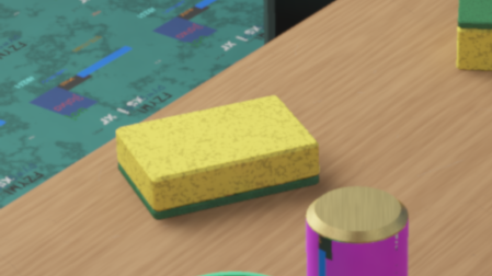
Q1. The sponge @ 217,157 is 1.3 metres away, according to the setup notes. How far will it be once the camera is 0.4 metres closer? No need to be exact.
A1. 0.9 metres

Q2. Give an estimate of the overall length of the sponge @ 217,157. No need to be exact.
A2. 0.1 metres

